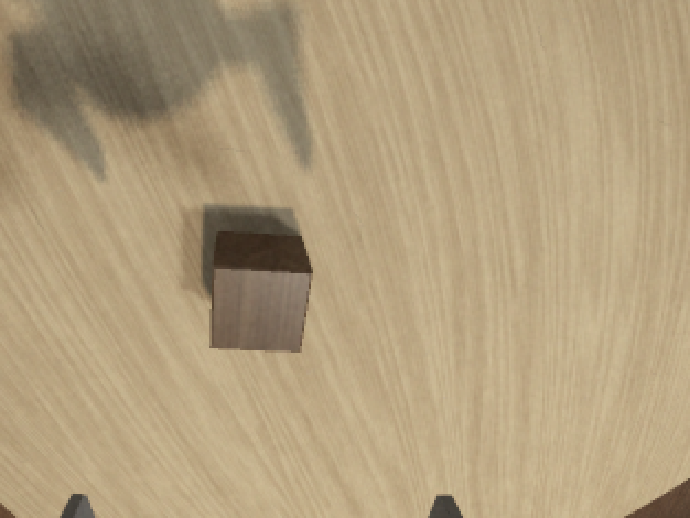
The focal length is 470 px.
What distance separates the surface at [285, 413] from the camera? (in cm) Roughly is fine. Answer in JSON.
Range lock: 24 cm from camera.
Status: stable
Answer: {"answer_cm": 24}
